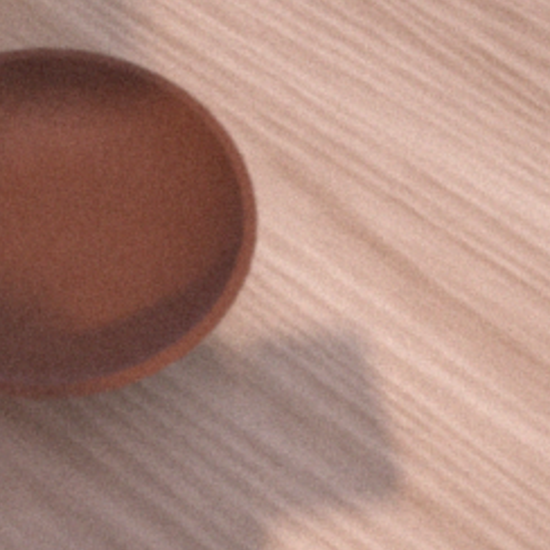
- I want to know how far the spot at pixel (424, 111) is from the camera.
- 8.6 in
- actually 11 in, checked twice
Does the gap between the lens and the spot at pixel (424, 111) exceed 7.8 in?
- yes
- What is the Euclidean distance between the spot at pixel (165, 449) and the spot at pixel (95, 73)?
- 4.5 in
